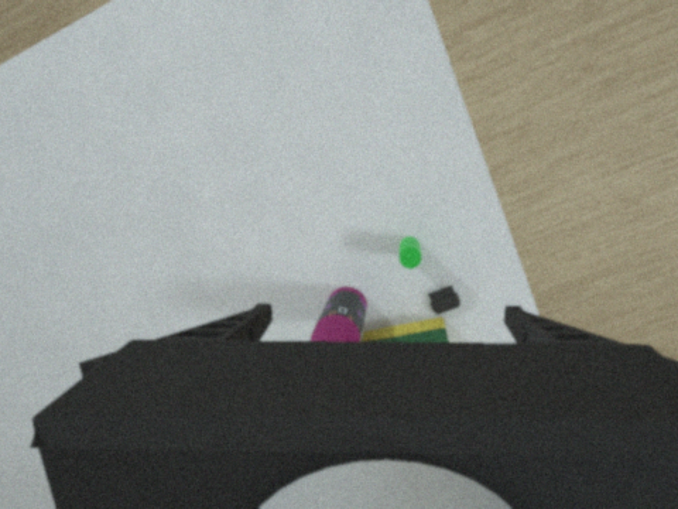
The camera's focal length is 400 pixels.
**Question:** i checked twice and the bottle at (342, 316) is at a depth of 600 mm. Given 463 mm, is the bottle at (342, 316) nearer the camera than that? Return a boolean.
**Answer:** False

